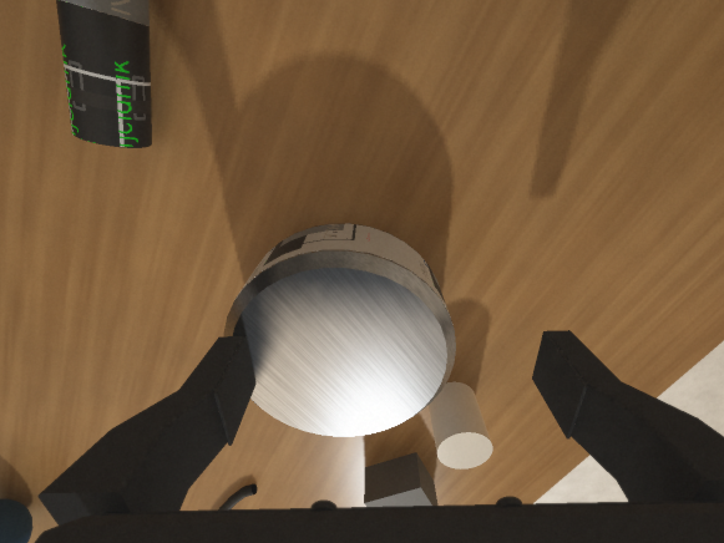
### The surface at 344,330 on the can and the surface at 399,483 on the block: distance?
approx. 12 cm

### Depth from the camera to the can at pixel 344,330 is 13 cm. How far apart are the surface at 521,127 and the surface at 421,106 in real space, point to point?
approx. 4 cm

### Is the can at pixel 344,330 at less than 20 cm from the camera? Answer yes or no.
yes

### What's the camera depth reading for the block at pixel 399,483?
approx. 20 cm

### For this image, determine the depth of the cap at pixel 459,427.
approx. 16 cm

